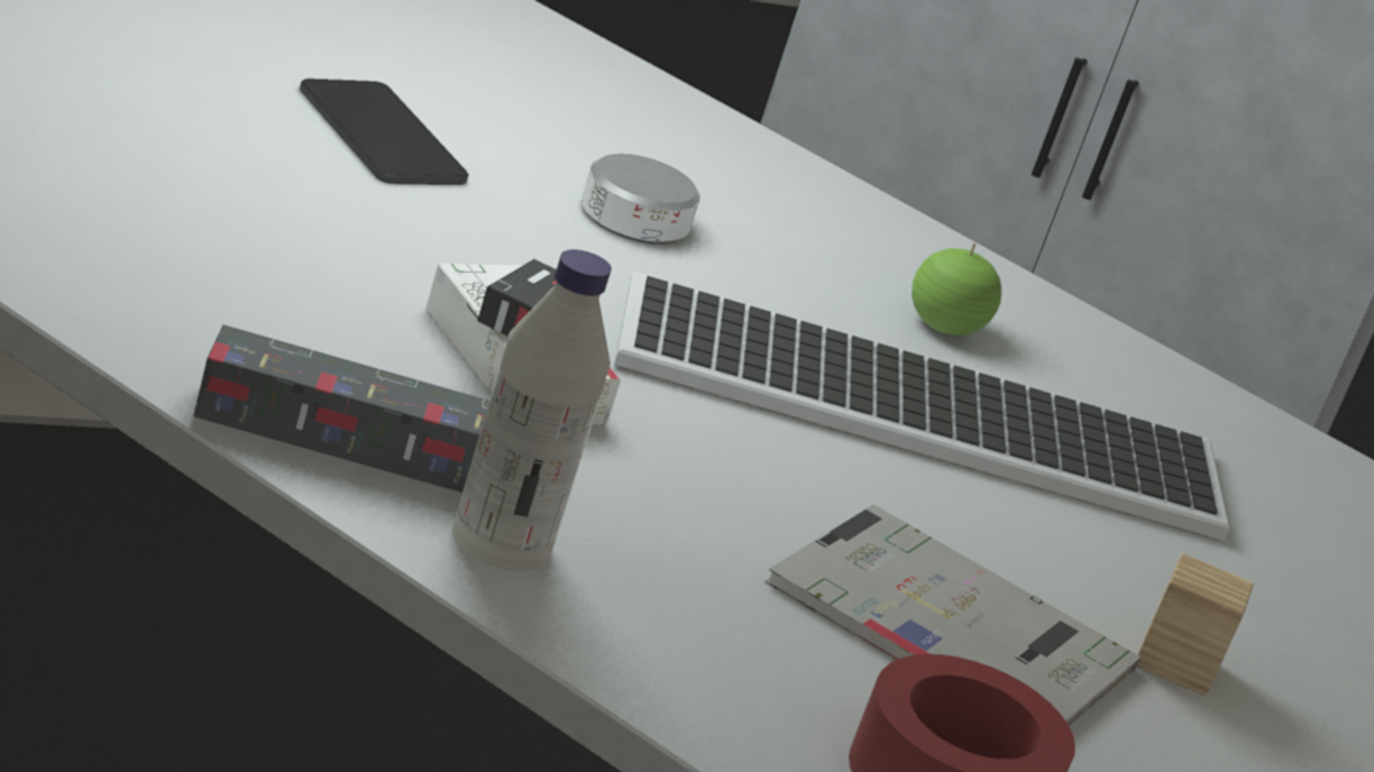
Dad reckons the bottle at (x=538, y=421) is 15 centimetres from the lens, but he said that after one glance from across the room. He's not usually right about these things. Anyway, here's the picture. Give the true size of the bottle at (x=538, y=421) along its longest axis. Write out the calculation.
Distance from the camera ~ 161.2 cm
Endpoints: (494, 565), (589, 251)
Span in pixels = sqrt((589 - 494)**2 + (565 - 251)**2) = 328 px
Focal length ~ 2830 px
Real span = distance from the camera * span in pixels / focal length = 161.2 * 328 / 2830 = 18.7 cm
